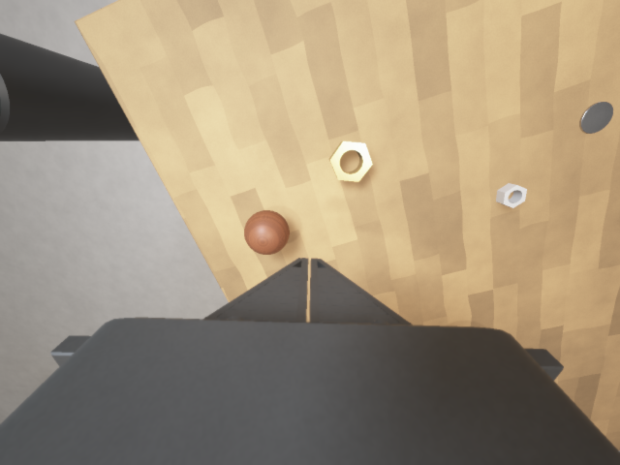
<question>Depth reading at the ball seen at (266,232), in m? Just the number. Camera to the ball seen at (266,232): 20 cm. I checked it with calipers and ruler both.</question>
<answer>0.2</answer>
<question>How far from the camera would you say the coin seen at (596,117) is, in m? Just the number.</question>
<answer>0.197</answer>
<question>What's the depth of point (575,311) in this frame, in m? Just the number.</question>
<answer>0.276</answer>
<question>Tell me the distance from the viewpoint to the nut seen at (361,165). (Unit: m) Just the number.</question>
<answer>0.203</answer>
